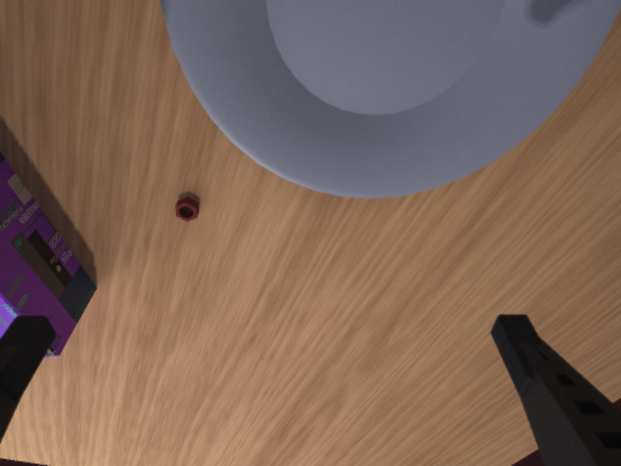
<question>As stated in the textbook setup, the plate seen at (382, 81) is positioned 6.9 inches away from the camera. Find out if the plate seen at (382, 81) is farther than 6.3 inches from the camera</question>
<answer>Yes.</answer>
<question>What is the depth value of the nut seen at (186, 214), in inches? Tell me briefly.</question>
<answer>8.7 inches.</answer>
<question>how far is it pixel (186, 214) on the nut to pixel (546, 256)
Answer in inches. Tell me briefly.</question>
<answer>Straight line: 8.2 inches.</answer>
